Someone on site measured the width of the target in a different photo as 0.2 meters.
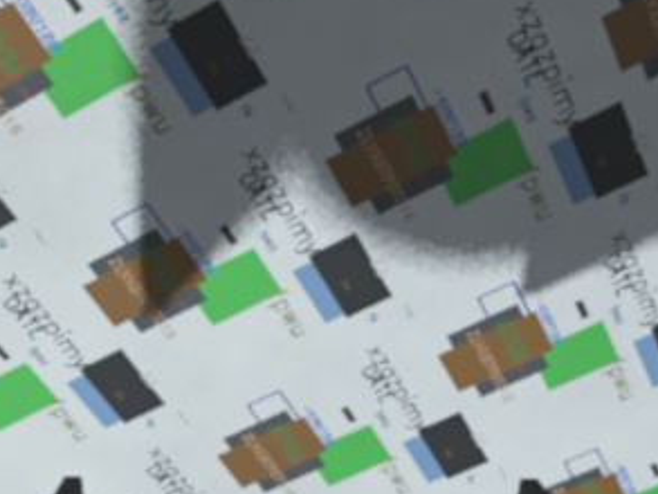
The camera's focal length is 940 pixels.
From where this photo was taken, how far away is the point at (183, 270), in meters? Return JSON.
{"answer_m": 0.171}
